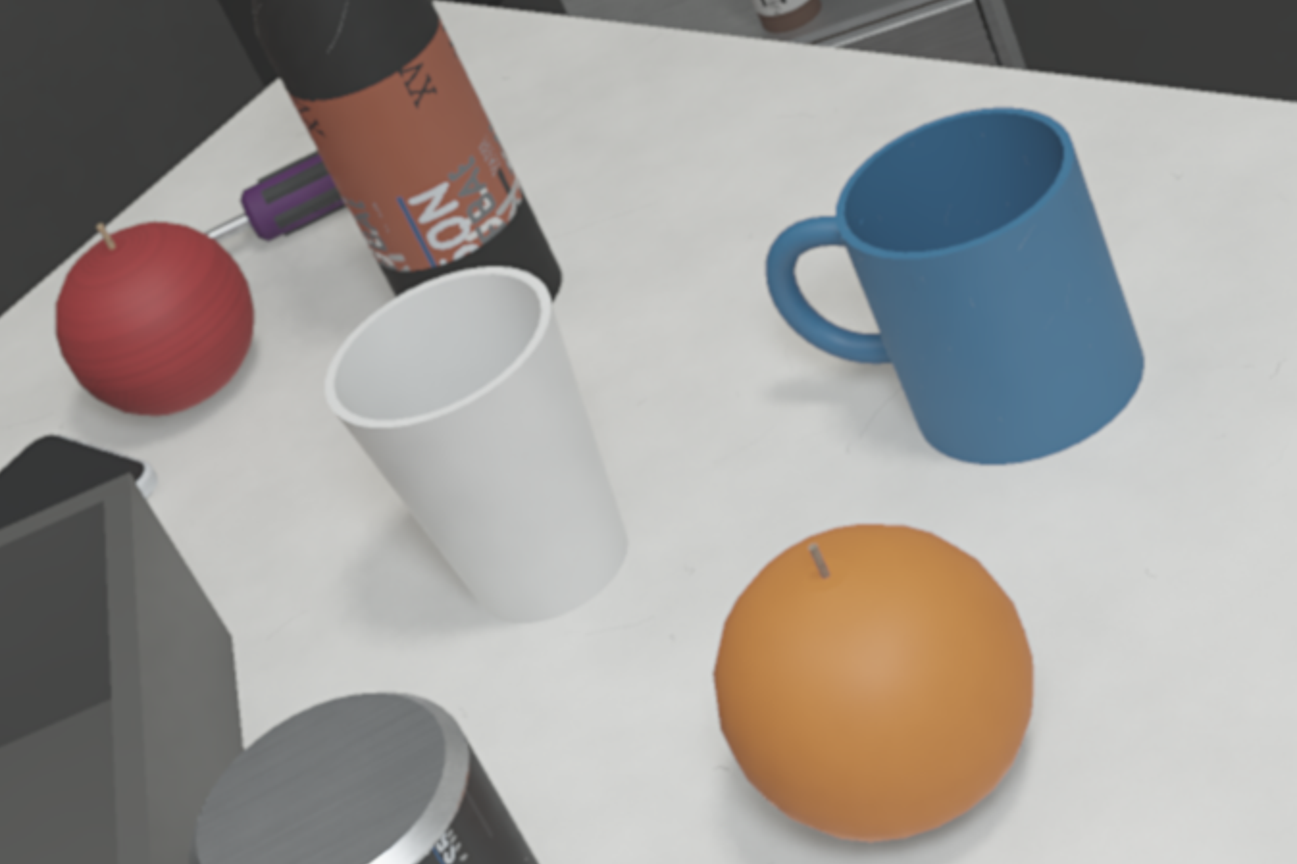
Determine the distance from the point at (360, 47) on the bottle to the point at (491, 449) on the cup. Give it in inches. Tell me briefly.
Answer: About 7.2 in, straight-line.
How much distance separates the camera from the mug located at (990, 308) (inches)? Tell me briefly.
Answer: 30.8 in, roughly.
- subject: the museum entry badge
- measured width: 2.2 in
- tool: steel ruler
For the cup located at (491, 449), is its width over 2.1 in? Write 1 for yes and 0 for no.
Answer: 1
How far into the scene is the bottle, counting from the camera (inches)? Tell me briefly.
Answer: 35.9 in from the camera.
